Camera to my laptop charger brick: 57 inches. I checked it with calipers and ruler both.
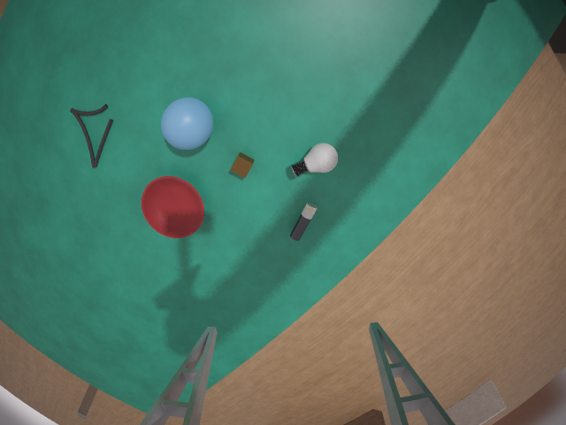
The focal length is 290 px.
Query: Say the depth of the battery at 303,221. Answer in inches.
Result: 14.3 inches
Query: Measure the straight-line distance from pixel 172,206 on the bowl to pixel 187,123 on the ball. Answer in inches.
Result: 5.1 inches
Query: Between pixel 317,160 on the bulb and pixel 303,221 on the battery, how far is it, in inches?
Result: 3.3 inches
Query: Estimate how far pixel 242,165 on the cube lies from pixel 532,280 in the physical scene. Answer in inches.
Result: 79.5 inches
